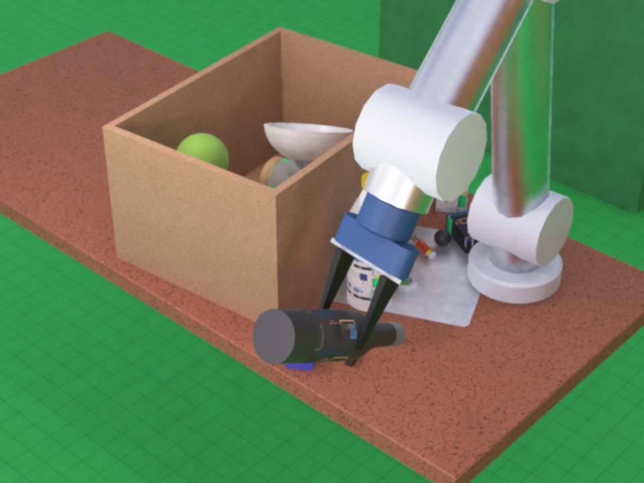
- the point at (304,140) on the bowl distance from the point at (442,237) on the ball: 0.9 ft
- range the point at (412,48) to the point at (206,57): 2.5 ft
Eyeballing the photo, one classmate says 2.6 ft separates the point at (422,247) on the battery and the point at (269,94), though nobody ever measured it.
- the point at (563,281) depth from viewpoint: 5.8 ft
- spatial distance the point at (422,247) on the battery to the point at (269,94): 1.2 ft
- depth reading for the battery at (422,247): 6 ft
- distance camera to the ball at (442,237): 6 ft
